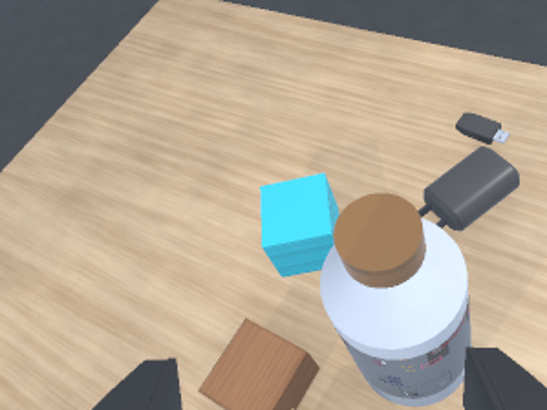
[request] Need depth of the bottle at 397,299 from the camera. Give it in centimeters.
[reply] About 19.5 cm.
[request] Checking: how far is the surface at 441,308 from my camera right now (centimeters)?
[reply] About 20 cm.
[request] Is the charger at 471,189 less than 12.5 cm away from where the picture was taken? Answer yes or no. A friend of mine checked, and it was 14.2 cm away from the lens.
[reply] No.
